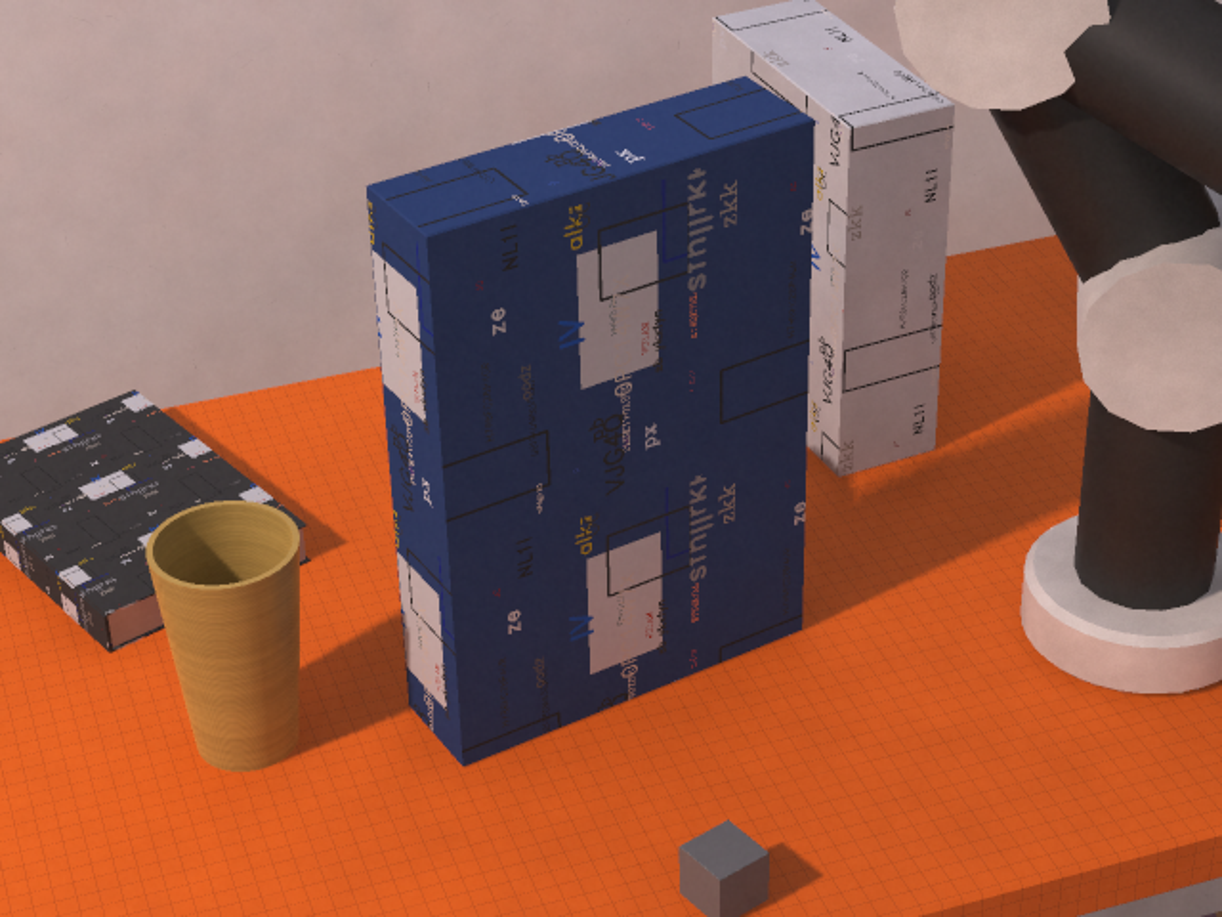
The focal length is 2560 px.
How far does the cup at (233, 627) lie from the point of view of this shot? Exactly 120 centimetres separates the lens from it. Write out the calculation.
Depth ≈ 120.0 cm (as stated)
No estimate is needed, so the answer is 120.0 cm.
